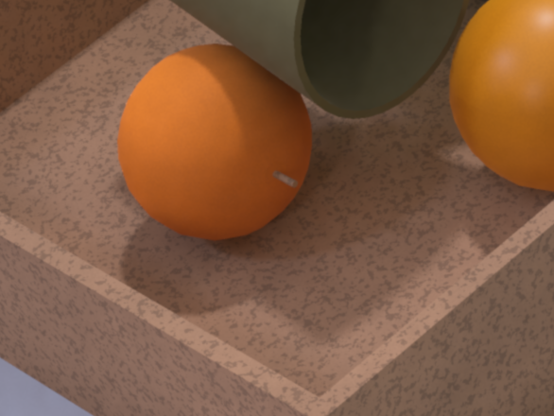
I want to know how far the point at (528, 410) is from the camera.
The camera is 1173 millimetres from the point at (528, 410).
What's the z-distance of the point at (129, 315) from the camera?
Around 1164 millimetres.
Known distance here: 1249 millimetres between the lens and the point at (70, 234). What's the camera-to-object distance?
The depth is 1249 millimetres.
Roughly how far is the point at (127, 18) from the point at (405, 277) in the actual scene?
I get 195 millimetres.
